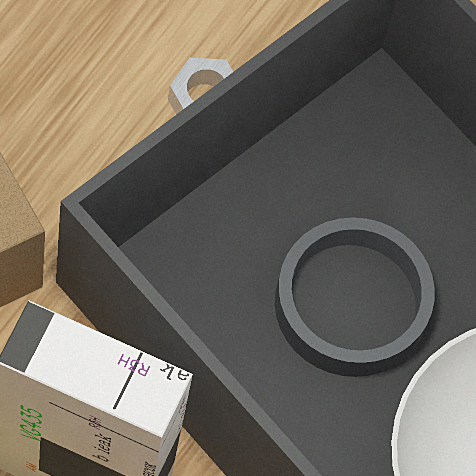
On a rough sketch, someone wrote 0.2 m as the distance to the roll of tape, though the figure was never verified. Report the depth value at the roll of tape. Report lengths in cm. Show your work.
Physical size ≈ 9.0 cm
Edge pixels: (281, 268), (426, 325)
Apparent size = √((426 − 281)² + (325 − 268)²) = 156 px
Focal length ≈ 2660 px
Depth = focal length × physical size / apparent size = 2660 × 9.0 / 156 = 153.5 cm
